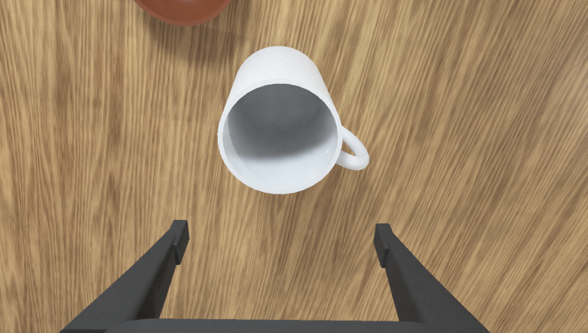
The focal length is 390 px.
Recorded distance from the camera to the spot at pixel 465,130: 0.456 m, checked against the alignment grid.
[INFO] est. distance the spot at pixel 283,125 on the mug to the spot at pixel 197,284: 0.265 m
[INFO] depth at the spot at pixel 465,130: 0.456 m
